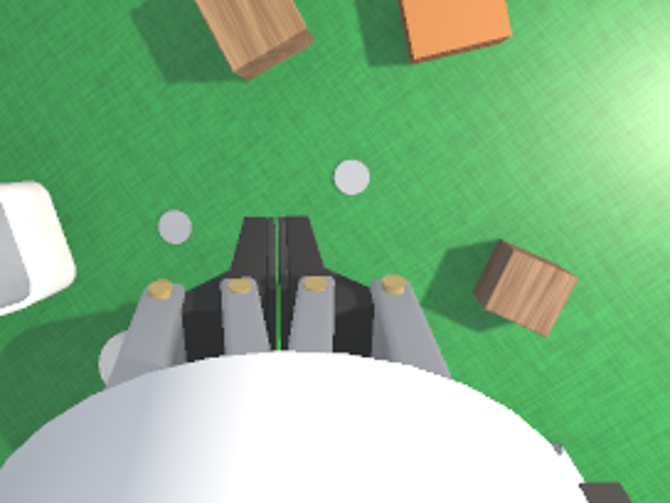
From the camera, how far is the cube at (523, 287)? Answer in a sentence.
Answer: The camera is 30.3 centimeters from the cube at (523, 287).
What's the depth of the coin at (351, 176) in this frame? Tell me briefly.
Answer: Roughly 32.9 centimeters.
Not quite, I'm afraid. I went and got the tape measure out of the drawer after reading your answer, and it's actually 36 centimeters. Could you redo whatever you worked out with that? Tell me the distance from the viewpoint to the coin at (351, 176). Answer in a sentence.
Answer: The answer is 36 centimeters.
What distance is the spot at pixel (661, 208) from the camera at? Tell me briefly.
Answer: 35.6 centimeters.
